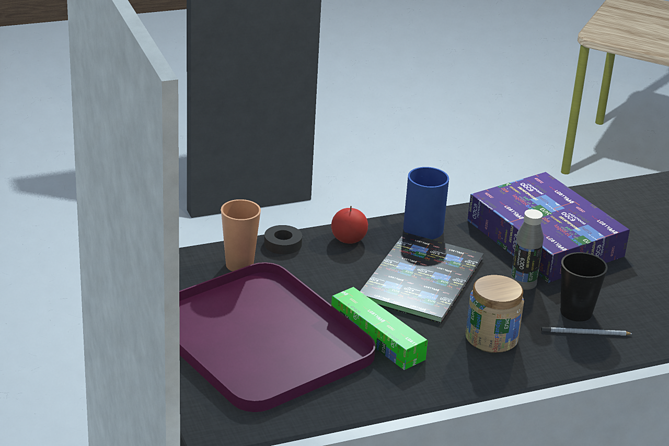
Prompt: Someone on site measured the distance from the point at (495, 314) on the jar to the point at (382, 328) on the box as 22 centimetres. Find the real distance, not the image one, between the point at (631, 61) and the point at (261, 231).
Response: 223 centimetres

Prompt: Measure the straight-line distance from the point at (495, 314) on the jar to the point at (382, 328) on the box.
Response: 22 centimetres

